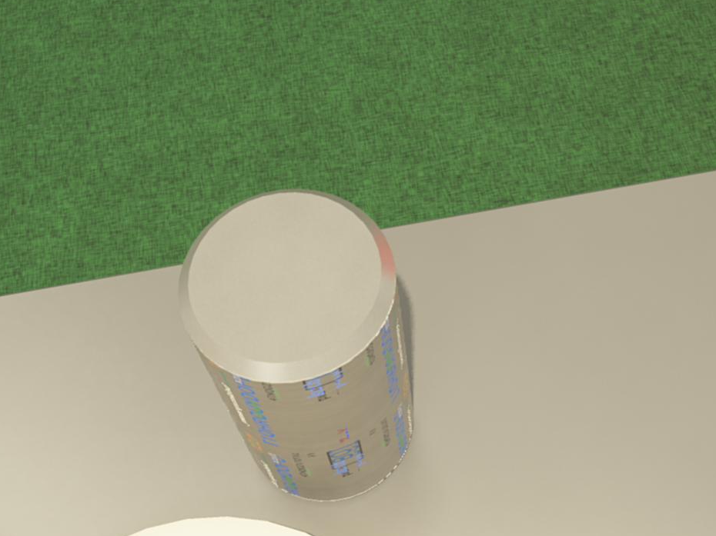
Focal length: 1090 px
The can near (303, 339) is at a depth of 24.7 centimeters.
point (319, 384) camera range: 25 centimeters
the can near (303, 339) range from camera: 24.7 centimeters
